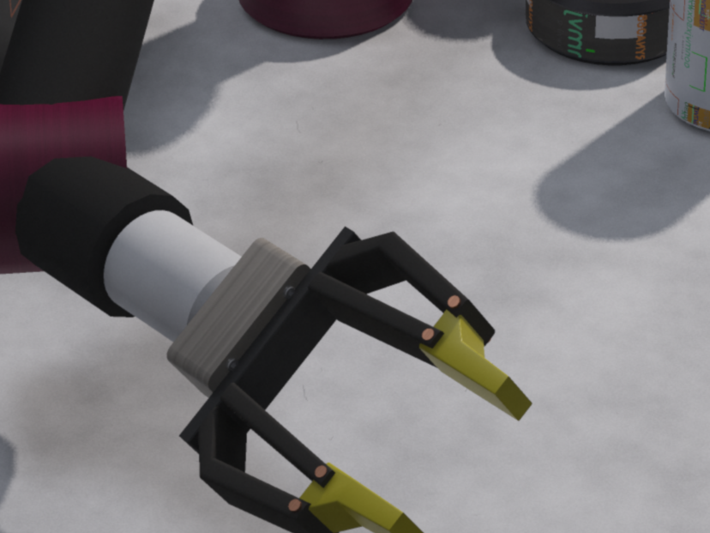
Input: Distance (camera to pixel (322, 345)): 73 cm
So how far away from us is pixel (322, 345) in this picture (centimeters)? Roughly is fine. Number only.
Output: 73
